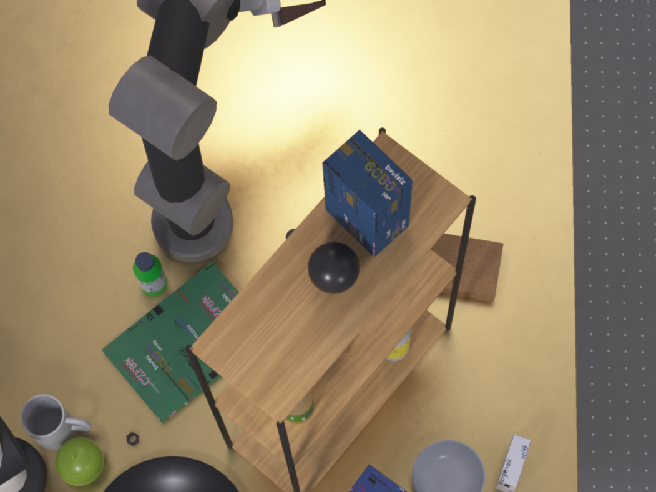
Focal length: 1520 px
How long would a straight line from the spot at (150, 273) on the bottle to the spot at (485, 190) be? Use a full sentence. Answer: The 3D distance between the spot at (150, 273) on the bottle and the spot at (485, 190) comes to 61 cm.
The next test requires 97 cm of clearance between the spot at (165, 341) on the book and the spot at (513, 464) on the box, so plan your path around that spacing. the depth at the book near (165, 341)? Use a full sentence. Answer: The distance between the lens and the book near (165, 341) is 259 cm.
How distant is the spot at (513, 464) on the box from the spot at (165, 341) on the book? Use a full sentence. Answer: Going straight from the spot at (165, 341) on the book to the spot at (513, 464) on the box covers 62 cm.
